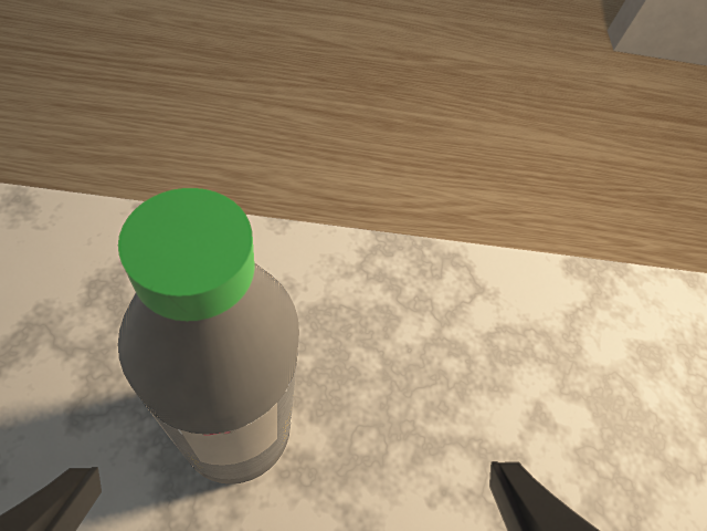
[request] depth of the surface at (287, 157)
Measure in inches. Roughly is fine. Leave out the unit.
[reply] 52
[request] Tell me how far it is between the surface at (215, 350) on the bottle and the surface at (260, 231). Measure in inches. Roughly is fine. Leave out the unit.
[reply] 8
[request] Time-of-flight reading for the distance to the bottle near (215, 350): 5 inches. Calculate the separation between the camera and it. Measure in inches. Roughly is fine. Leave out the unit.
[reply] 5
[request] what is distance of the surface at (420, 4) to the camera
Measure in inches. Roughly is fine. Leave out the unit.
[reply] 65
